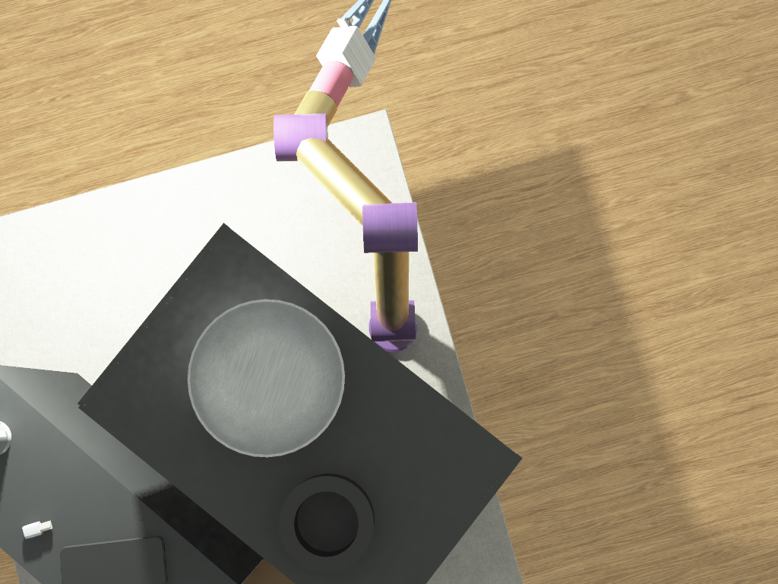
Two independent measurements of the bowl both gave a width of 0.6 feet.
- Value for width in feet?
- 0.6 feet
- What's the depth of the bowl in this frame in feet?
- It's 4.4 feet away.
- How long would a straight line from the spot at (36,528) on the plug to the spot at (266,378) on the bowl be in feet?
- It comes to 1.5 feet.
